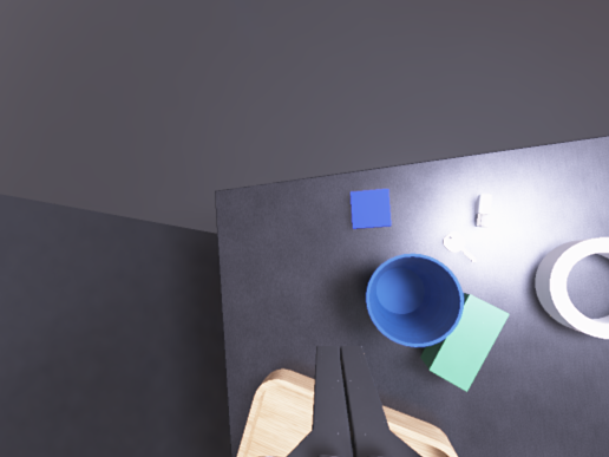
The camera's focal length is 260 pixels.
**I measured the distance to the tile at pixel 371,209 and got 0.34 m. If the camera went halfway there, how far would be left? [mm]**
170

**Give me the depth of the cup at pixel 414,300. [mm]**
322

